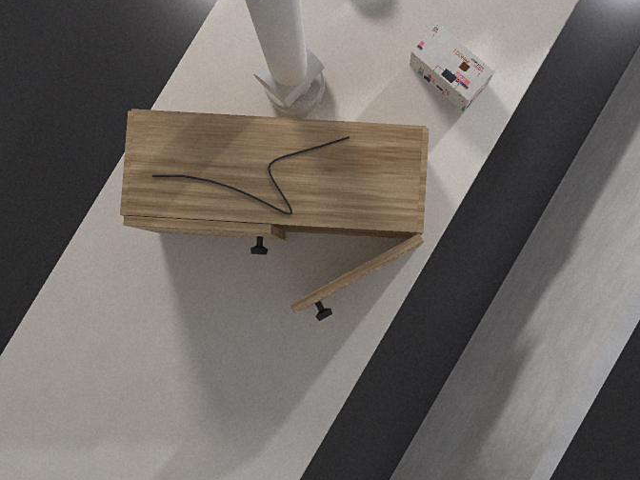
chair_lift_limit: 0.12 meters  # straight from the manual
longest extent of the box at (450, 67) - 0.12 meters.
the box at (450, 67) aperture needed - 0.09 meters.
